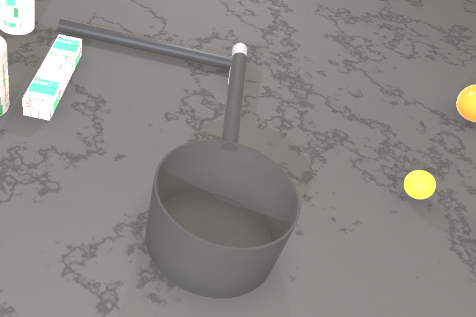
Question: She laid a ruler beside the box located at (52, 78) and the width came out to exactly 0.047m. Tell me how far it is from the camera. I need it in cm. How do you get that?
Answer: Physical size ≈ 4.7 cm (from the question)
Opposite edges: (38, 70), (67, 83)
Size in the image = √((67 − 38)² + (83 − 70)²) = 32 px
Focal length ≈ 550 px
Distance = focal length × physical size ÷ size in the image = 550 × 4.7 ÷ 32 = 80.8 cm
